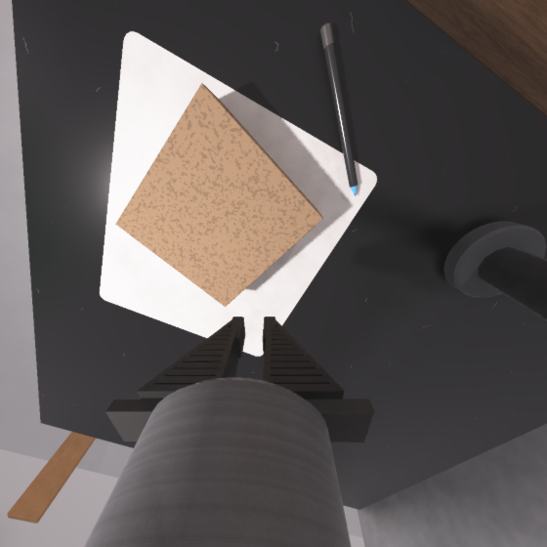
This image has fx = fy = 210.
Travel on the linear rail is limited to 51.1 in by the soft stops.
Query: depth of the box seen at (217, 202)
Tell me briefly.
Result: Around 7.6 in.
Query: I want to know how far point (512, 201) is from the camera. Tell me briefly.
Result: The camera is 8.8 in from point (512, 201).
